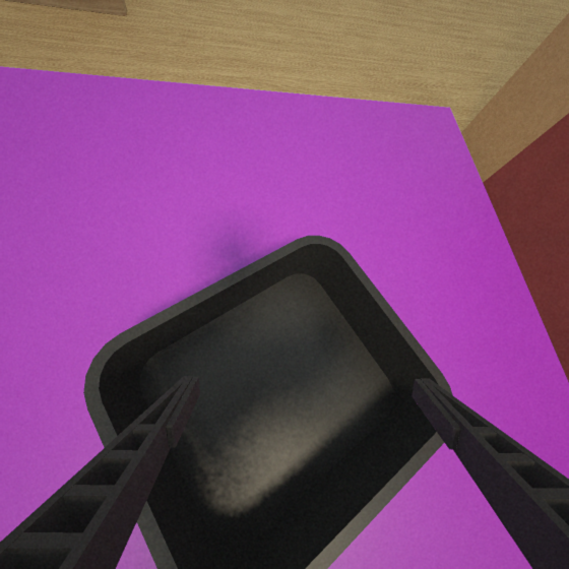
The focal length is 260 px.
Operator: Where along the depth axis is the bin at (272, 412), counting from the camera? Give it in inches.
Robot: About 7.8 inches
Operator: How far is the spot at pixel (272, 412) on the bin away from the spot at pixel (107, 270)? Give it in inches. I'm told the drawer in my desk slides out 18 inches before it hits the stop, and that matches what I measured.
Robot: About 7.1 inches
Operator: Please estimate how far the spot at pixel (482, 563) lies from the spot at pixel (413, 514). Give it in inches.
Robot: About 2.3 inches
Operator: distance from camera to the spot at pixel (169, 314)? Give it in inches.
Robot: About 6.1 inches
